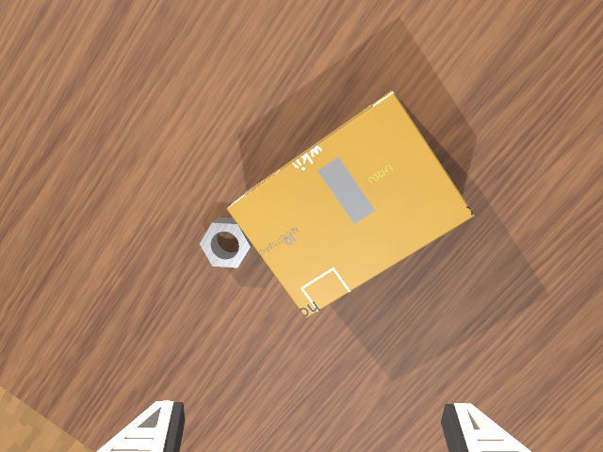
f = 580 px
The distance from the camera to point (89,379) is 0.47 m.
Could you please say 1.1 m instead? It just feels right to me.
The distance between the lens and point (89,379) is 0.47 m.
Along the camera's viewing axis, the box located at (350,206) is 0.35 m out.
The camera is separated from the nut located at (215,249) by 0.41 m.
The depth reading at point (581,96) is 0.37 m.
